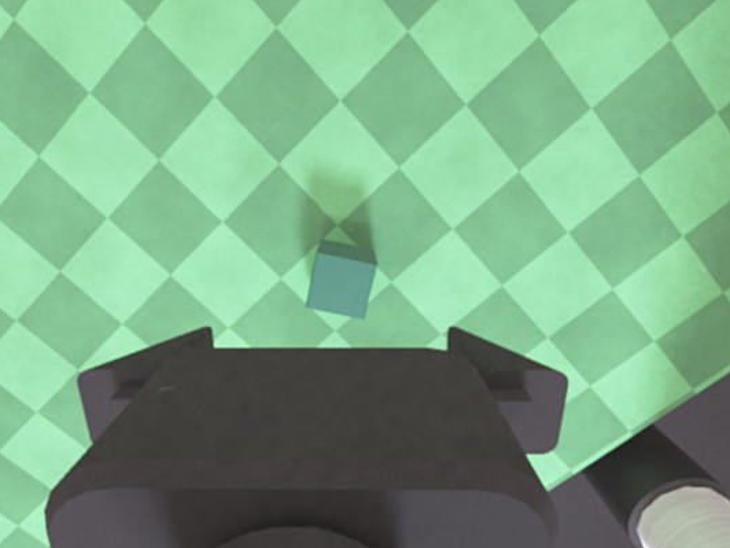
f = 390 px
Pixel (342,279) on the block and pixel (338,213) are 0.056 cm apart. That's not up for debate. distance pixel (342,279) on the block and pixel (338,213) Roughly 0.056m. The 0.056 cm figure must have the wrong number or unit.
